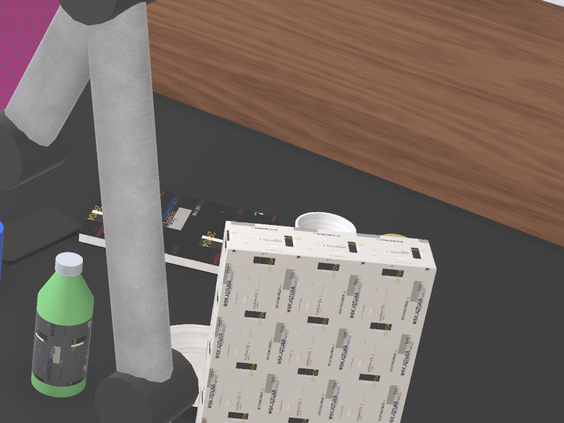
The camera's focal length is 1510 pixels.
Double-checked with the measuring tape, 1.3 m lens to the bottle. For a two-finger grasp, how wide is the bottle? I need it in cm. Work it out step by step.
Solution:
Depth = 130.0 cm (from the question)
Opposite edges: (35, 322), (90, 327)
Size in pixels = √((90 − 35)² + (327 − 322)²) = 55 px
True size = depth × size in pixels / focal length = 130.0 × 55 / 1510 = 4.7 cm
